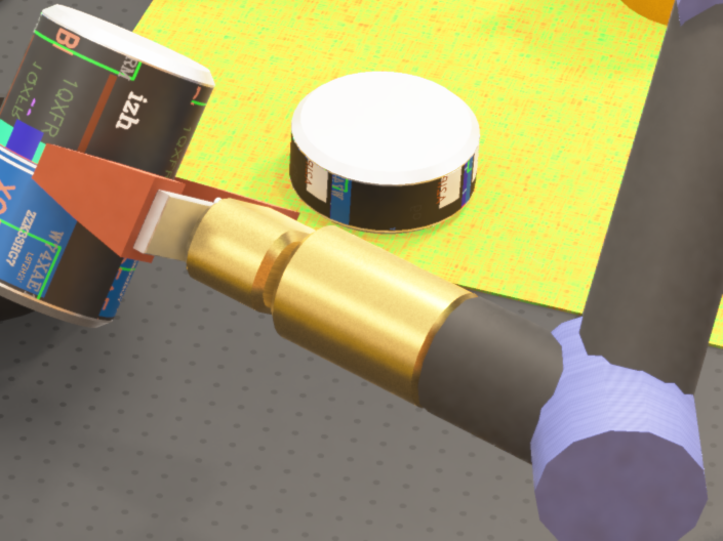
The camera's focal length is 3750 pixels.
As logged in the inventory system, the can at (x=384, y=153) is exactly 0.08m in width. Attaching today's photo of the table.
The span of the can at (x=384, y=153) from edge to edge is 0.08m.
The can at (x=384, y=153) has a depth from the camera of 1.6m.
